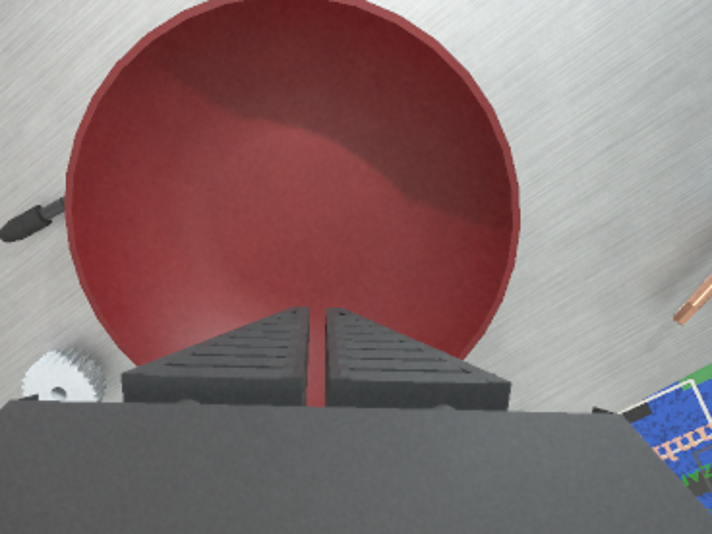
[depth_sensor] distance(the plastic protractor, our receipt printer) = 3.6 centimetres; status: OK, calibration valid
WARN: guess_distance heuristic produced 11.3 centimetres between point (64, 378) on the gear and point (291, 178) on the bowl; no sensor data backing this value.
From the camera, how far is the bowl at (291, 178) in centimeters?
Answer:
Approx. 26.1 centimetres
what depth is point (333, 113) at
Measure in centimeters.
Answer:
Approx. 25.2 centimetres
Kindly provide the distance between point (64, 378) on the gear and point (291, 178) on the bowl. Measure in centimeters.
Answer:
Approx. 15.1 centimetres
